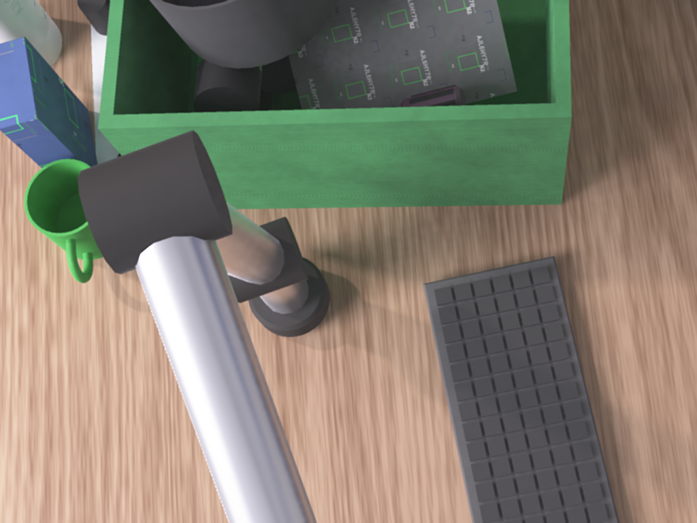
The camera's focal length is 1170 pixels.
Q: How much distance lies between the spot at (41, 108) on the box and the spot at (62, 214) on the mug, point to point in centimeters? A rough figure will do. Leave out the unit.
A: 16
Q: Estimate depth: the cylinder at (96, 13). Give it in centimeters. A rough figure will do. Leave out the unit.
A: 124
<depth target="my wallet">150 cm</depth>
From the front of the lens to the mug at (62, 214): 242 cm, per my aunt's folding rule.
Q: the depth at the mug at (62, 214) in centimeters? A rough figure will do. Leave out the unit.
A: 242
